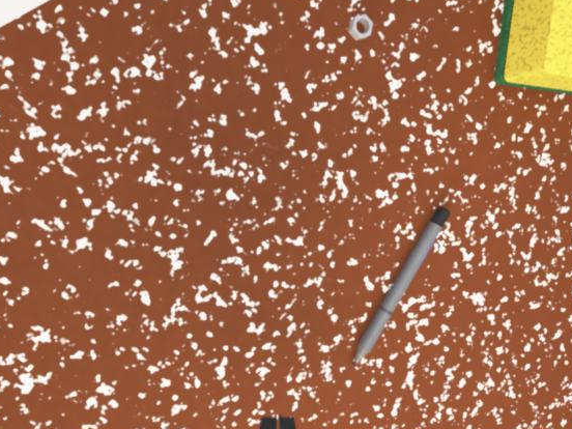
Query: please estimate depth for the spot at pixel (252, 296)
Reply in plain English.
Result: 20.5 cm.
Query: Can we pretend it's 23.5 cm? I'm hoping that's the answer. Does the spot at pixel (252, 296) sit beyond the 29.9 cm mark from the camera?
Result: Nope.
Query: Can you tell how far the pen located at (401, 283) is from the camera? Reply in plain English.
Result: It's about 22 cm away.
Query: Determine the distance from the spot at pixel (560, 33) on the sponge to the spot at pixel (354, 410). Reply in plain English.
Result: Estimated: 21.9 cm.
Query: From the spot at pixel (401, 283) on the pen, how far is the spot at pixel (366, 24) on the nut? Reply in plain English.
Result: They're about 13.3 cm apart.
